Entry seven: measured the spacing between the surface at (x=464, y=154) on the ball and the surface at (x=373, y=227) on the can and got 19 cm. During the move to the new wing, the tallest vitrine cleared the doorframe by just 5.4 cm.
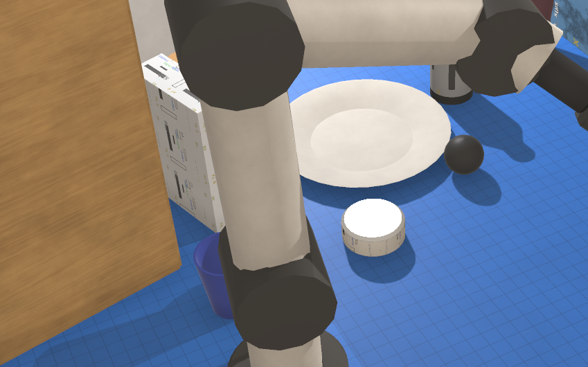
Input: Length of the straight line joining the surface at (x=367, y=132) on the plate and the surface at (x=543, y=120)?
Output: 27.4 cm
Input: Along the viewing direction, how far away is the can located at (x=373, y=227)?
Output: 144.9 cm
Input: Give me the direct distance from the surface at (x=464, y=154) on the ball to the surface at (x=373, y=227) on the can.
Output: 19 cm
